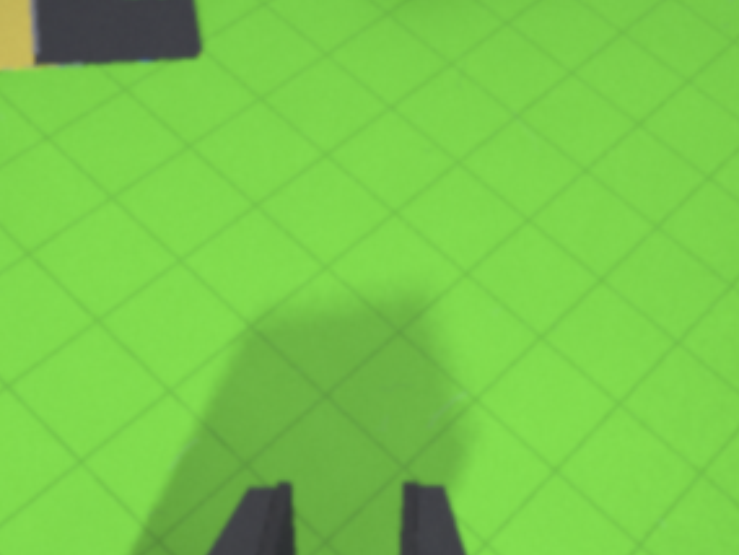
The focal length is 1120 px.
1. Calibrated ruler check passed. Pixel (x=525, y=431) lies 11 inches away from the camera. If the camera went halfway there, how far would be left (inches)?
5.5 inches
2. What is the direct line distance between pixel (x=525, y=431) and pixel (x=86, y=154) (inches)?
5.5 inches
